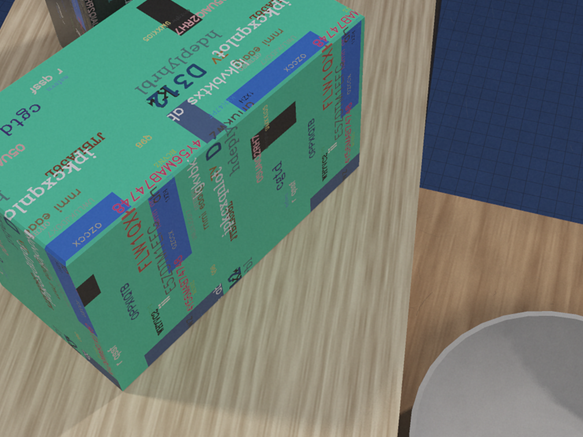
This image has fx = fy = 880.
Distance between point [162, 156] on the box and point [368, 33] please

It's about 165mm.

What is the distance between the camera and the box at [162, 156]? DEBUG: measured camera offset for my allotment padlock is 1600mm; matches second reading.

Looks like 244mm.

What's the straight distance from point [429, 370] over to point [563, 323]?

85mm

